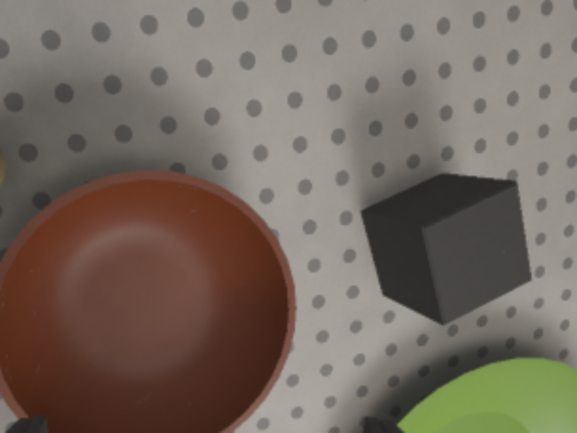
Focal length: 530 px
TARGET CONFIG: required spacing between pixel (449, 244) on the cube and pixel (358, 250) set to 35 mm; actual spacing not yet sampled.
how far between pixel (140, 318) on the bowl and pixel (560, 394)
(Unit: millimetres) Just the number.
217
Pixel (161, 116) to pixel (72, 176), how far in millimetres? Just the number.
39
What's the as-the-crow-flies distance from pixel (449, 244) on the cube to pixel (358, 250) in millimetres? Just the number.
44
